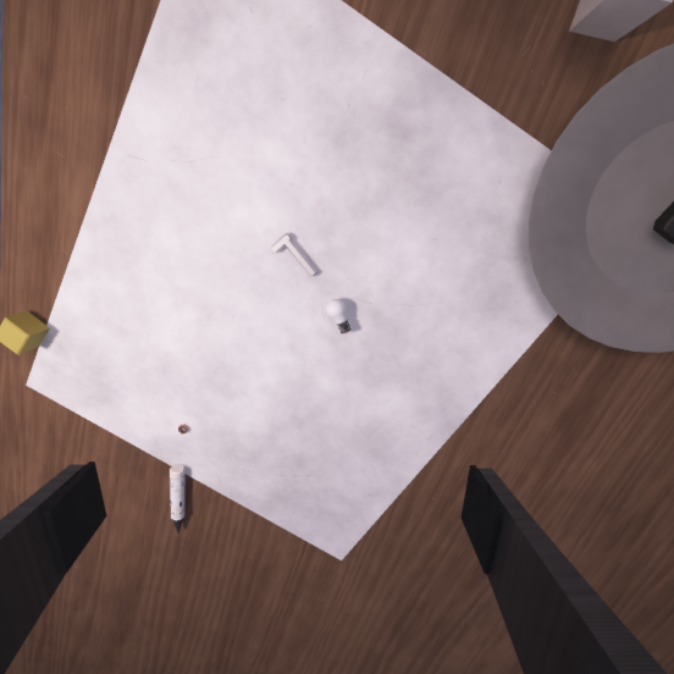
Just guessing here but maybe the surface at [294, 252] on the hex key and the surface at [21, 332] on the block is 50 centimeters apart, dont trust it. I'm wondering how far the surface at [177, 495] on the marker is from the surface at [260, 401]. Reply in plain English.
Estimated: 16.2 centimeters.
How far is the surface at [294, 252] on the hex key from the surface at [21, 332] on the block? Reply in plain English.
Roughly 29.4 centimeters.
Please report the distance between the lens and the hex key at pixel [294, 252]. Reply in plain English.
It's roughly 36 centimeters from the lens.
